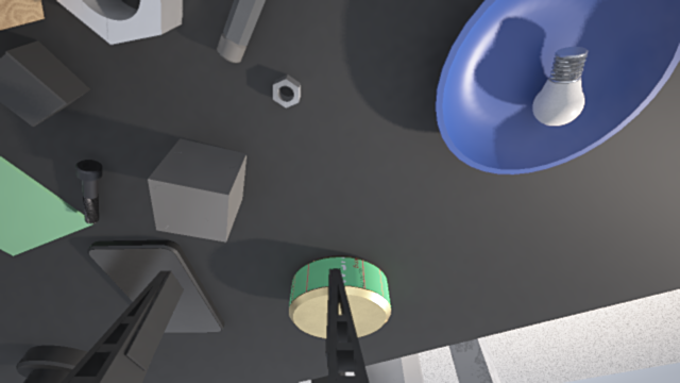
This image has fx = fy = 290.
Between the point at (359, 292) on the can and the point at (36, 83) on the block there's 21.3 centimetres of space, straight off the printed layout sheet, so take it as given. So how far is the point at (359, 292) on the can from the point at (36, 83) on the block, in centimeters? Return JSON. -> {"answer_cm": 21.3}
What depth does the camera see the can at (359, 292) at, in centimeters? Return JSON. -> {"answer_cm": 21.8}
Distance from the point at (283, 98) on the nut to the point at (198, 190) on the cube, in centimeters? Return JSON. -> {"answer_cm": 6.3}
